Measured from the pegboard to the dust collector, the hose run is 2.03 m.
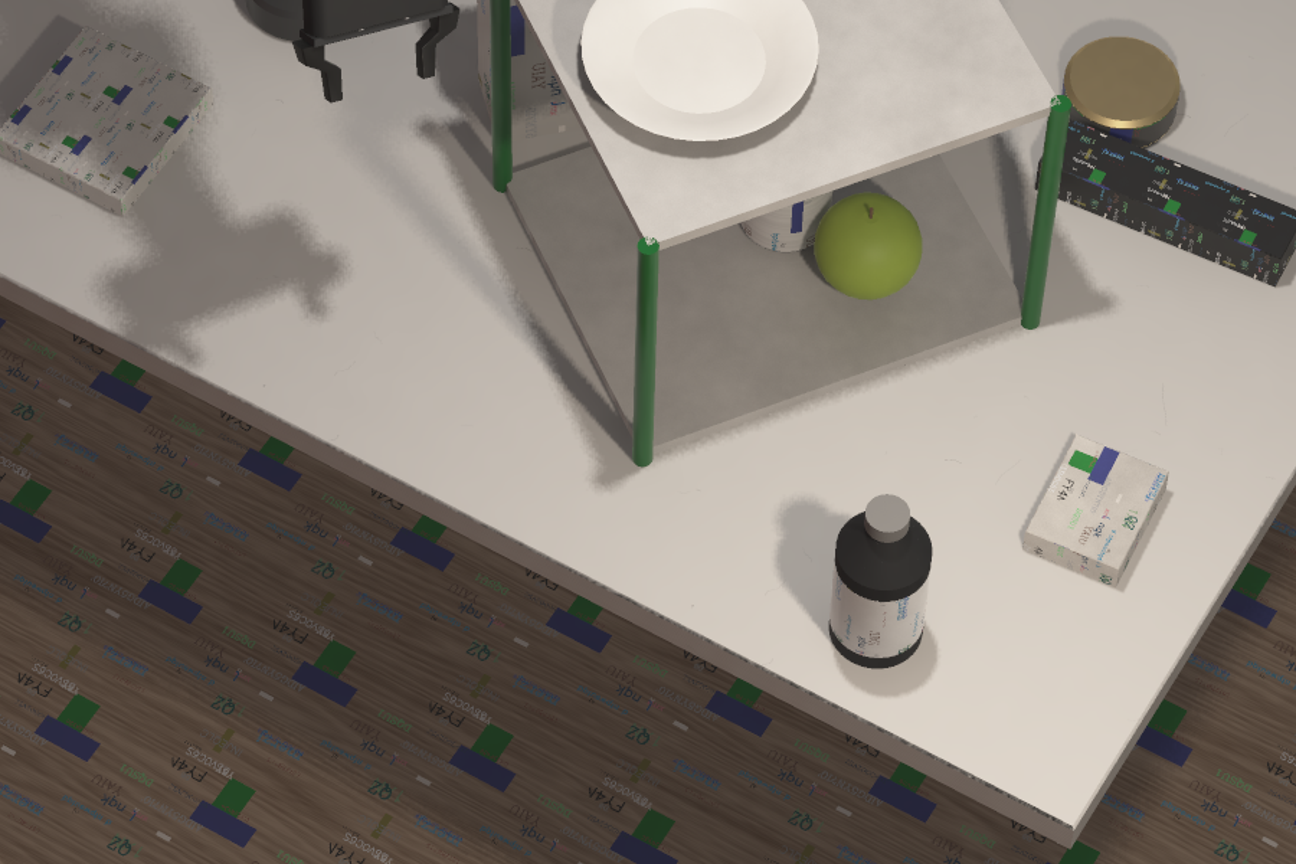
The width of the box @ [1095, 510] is 0.07 m.
